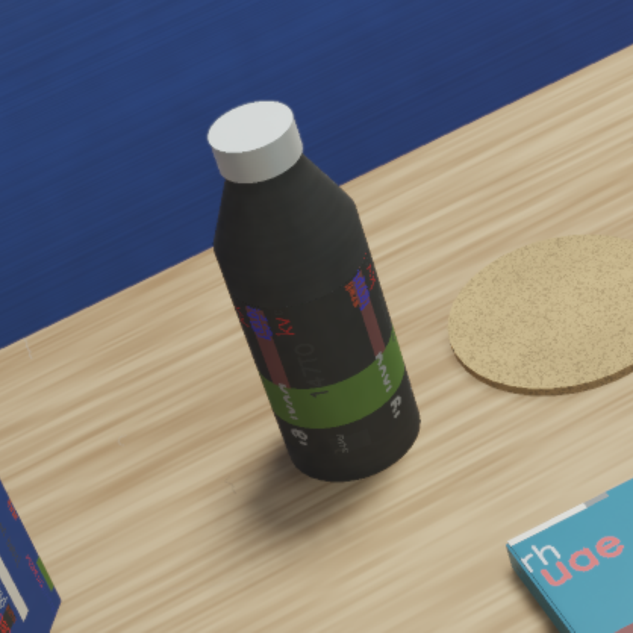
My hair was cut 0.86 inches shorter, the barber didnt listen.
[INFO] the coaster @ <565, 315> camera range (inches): 28.7
